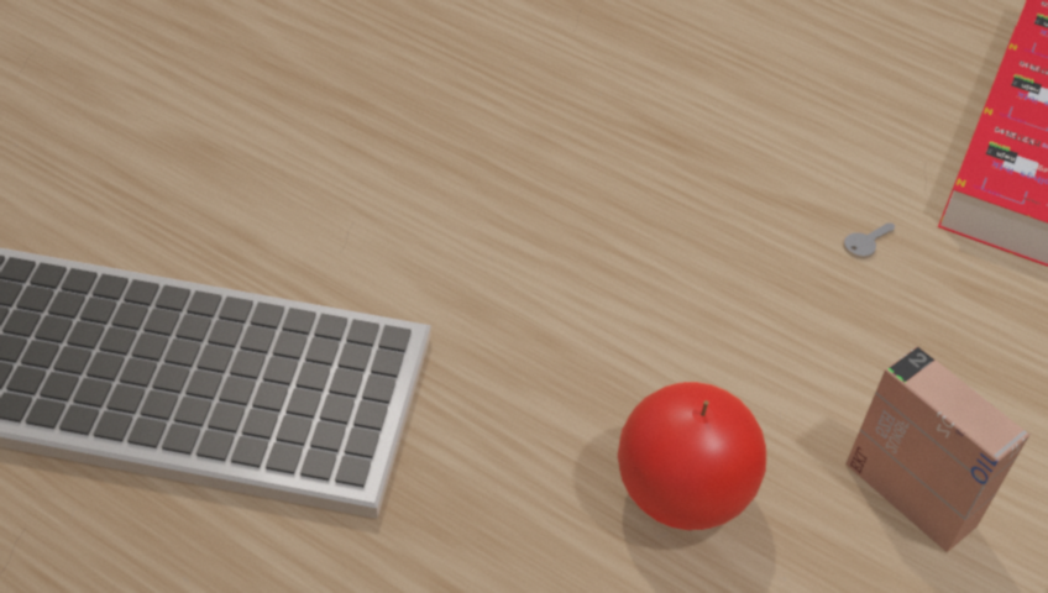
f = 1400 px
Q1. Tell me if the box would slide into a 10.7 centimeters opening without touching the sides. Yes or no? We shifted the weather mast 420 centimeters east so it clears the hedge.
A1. Yes

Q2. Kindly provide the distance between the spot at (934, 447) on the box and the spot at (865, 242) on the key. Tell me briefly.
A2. roughly 21.4 centimeters

